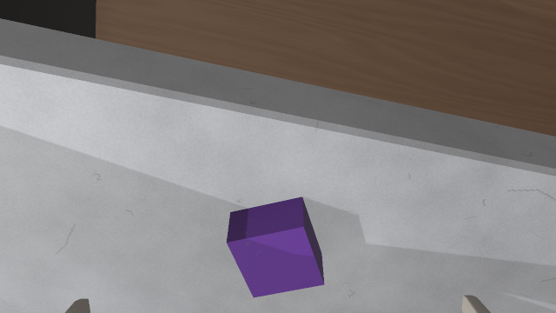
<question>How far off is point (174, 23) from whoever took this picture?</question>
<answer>Seen from the camera, point (174, 23) lies at a depth of 96.9 cm.</answer>
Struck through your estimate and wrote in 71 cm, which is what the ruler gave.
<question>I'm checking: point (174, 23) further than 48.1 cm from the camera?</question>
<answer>Yep.</answer>
